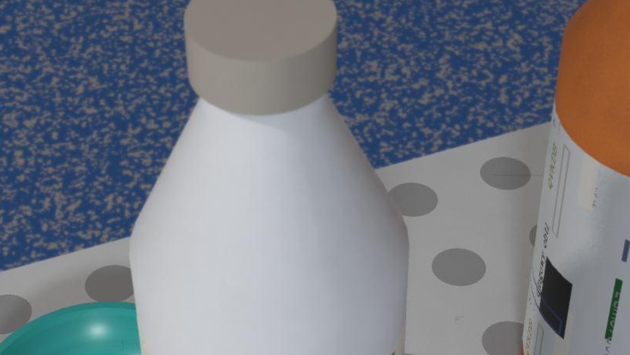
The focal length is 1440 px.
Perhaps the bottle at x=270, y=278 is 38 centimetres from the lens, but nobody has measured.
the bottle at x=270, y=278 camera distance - 29 centimetres
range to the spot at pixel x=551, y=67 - 205 centimetres
